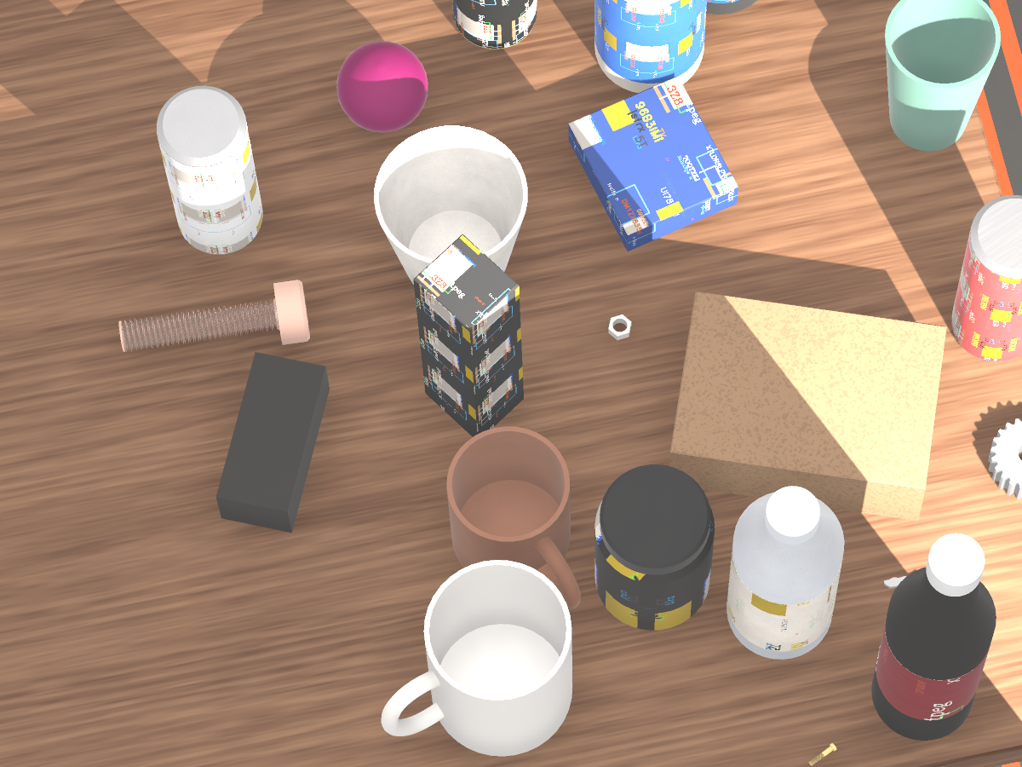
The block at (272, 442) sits 2.31 metres from the camera.
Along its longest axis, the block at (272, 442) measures 0.1 metres.
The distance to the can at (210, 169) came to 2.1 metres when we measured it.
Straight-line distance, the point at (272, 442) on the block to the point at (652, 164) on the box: 0.27 metres.
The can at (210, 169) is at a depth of 2.1 metres.
